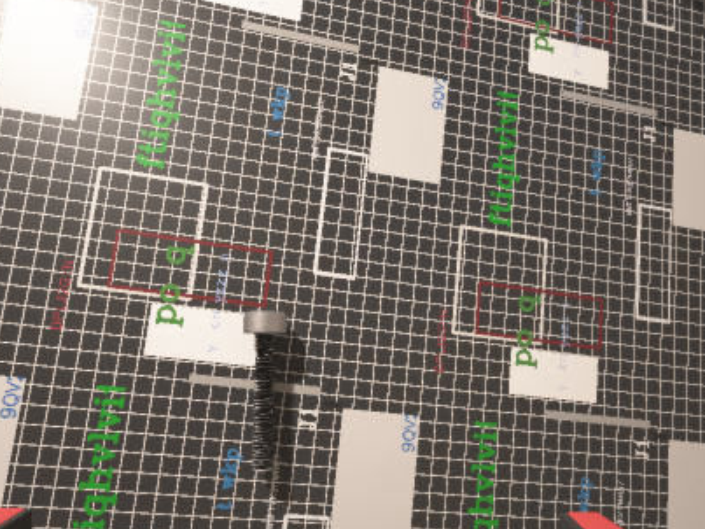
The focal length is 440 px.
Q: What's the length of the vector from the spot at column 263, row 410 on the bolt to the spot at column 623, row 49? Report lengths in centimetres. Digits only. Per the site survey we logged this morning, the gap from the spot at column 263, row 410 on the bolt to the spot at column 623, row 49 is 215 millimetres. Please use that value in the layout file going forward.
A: 21.5
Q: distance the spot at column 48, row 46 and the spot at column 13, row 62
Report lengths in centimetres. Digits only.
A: 1.3
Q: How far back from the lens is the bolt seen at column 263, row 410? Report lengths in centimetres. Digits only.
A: 14
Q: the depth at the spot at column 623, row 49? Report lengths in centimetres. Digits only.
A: 20.9
